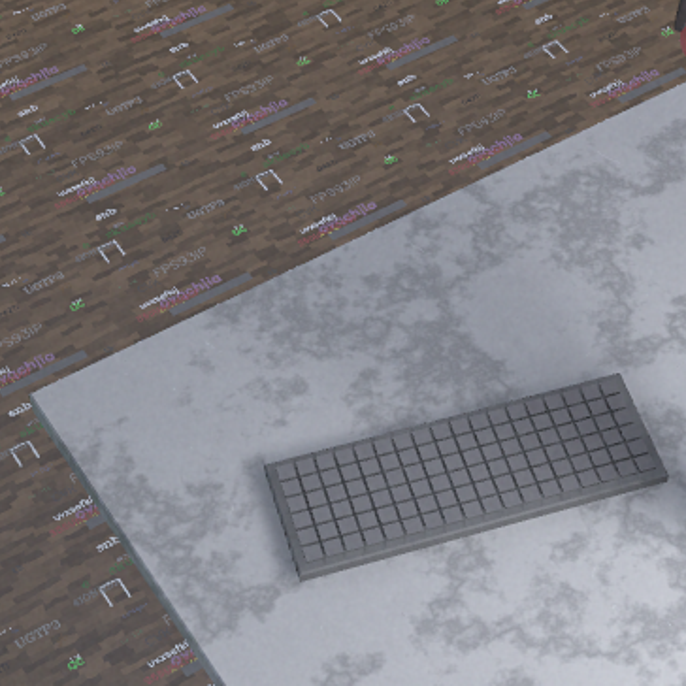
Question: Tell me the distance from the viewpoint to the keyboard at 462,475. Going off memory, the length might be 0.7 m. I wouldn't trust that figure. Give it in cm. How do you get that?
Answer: Real size ≈ 35.6 cm
Edge pixels: (280, 524), (642, 425)
Apparent size = √((642 − 280)² + (524 − 425)²) = 375 px
Focal length ≈ 2130 px
Distance from the camera = focal length × real size ÷ apparent size = 2130 × 35.6 ÷ 375 = 202.2 cm
